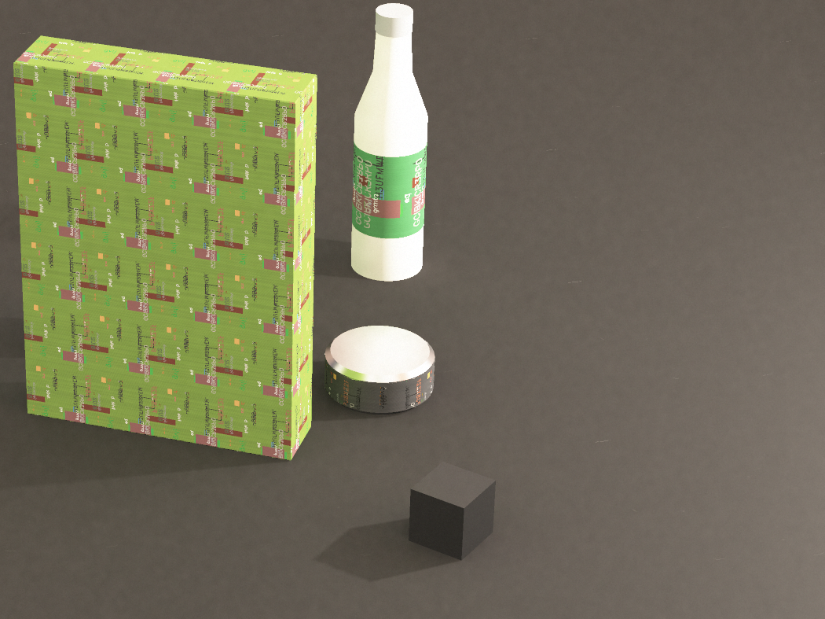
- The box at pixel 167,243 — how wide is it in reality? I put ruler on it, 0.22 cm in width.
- I think there's been a mix-up: it looks like 0.22 metres, not 0.22 cm.
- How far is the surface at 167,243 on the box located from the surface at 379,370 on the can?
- About 0.21 metres, straight-line.
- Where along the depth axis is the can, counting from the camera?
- Somewhere near 2.16 metres.
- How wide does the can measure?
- It's about 0.08 metres across.
